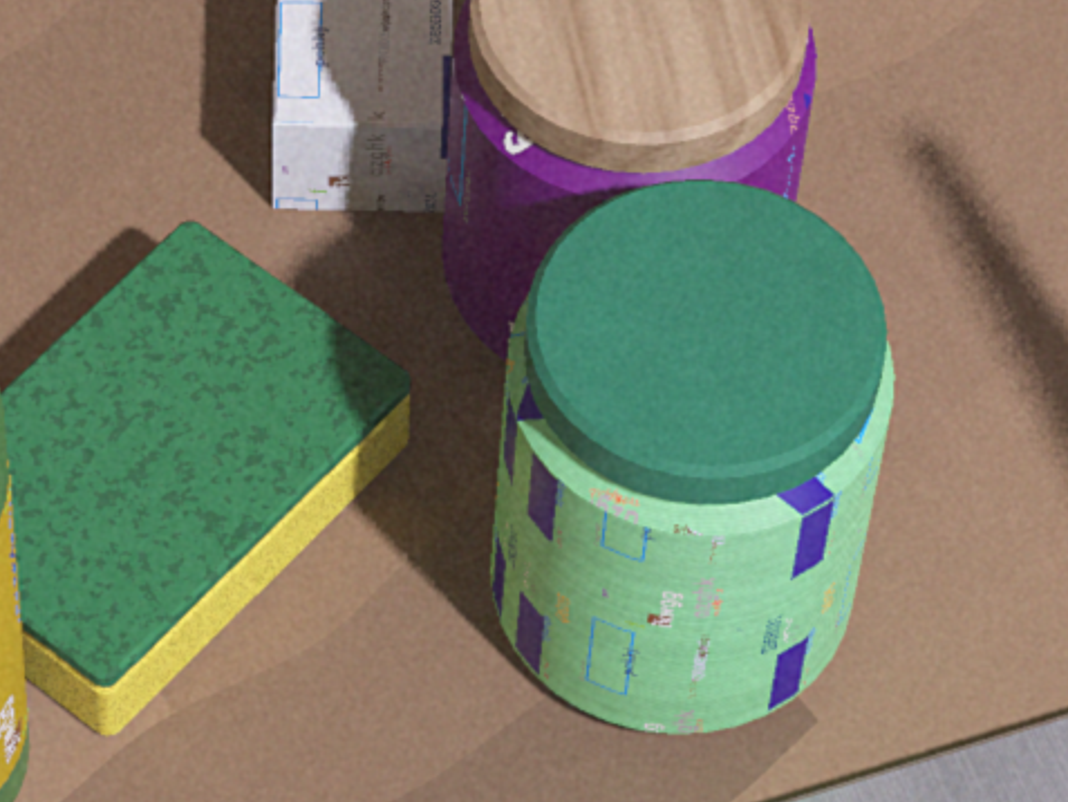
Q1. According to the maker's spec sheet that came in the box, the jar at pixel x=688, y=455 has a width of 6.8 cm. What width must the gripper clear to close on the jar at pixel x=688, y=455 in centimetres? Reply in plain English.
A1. The jar at pixel x=688, y=455 has a width of 6.8 cm.

